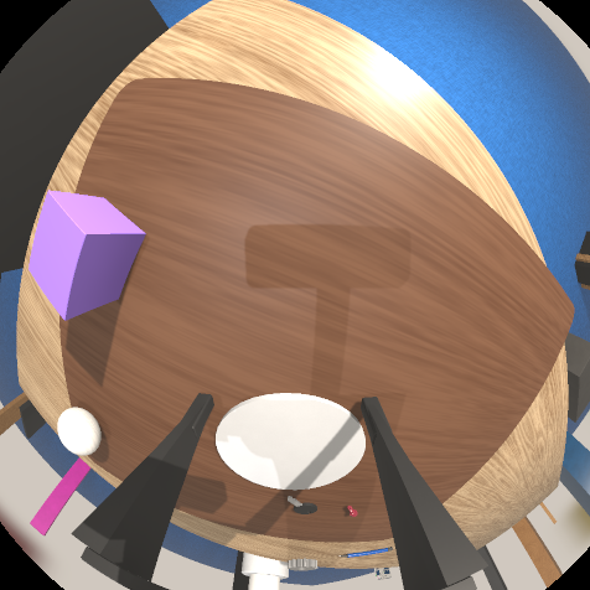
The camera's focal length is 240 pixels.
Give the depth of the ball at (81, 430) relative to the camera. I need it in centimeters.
Looks like 10.7 cm.
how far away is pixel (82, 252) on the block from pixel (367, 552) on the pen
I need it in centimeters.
Around 48.5 cm, point to point.
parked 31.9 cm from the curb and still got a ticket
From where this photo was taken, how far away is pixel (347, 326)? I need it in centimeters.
Maybe 11.3 cm.
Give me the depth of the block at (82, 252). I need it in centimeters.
Estimated at 6.5 cm.
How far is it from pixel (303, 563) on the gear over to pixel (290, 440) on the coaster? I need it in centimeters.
Roughly 34.6 cm.
